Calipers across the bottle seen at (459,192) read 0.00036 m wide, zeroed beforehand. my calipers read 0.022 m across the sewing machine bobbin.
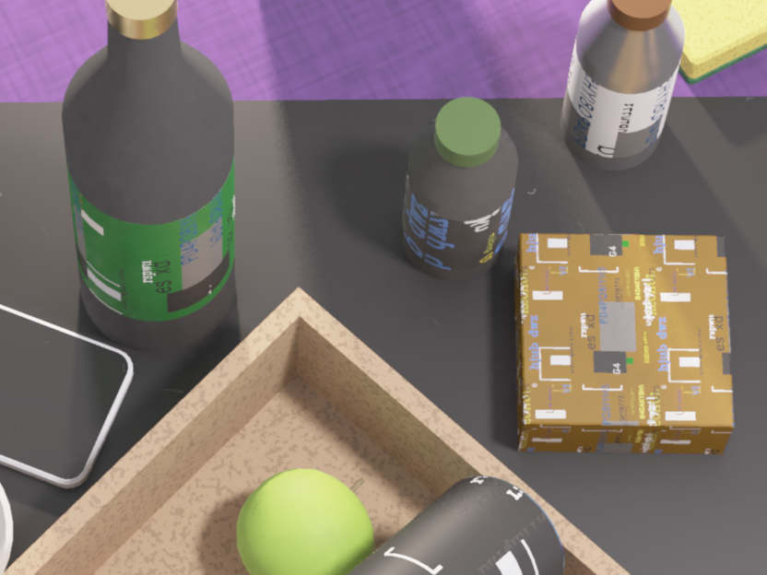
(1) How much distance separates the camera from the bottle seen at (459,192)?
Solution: 1.57 m, roughly.
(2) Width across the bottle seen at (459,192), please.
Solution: It looks closer to 0.05 m, so I'd double-check that 0.00036 m.
